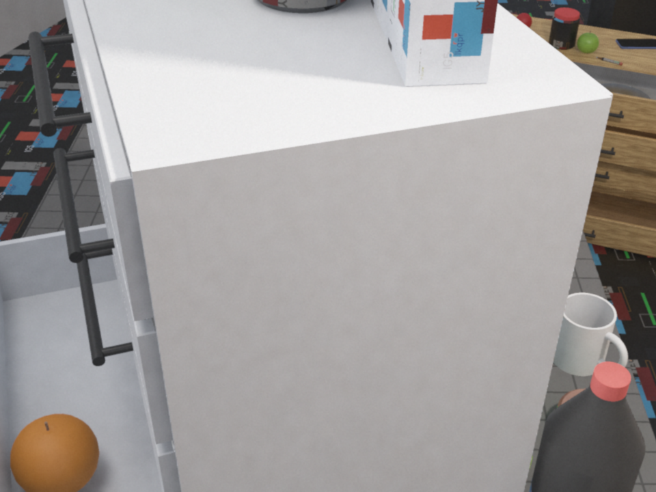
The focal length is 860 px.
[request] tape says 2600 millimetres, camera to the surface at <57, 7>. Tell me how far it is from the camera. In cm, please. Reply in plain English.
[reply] Based on your figure, 260 centimetres.
